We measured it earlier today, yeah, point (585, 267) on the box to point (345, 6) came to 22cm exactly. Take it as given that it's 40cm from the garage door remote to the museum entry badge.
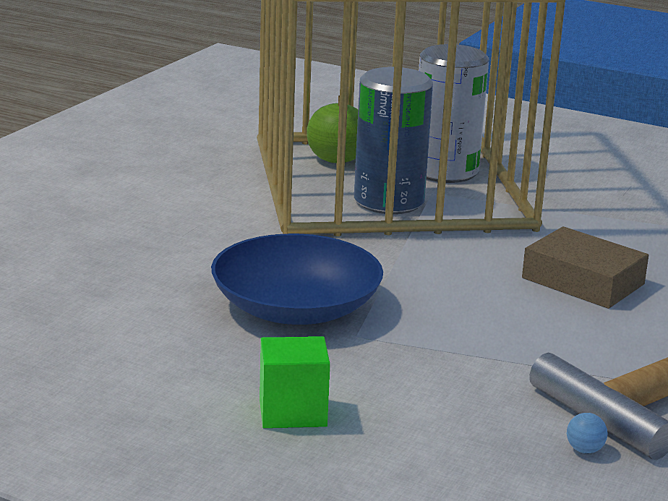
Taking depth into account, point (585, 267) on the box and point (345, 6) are 22cm apart.
